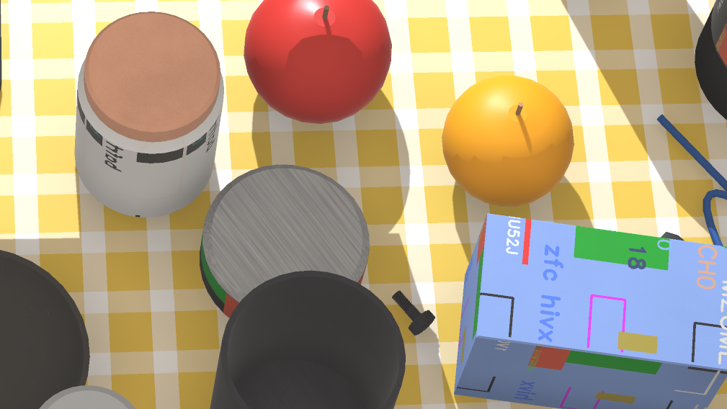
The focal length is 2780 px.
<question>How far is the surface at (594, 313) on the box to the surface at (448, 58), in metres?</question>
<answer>0.2</answer>
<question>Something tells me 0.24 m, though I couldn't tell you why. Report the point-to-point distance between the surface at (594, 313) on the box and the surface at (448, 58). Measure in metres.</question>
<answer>0.2</answer>
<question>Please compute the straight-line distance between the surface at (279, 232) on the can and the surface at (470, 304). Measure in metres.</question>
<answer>0.1</answer>
